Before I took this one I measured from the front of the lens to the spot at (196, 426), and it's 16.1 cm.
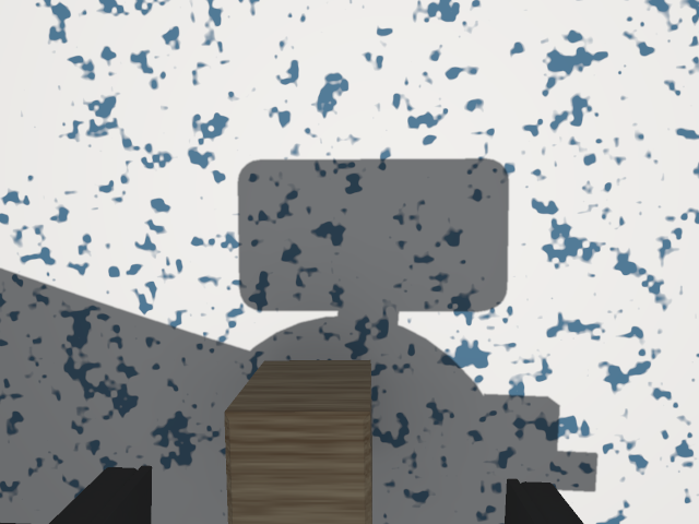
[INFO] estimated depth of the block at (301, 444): 11.3 cm.
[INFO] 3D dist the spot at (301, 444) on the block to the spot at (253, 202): 7 cm.
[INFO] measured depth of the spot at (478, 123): 15.1 cm.
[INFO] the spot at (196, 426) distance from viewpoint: 16.1 cm.
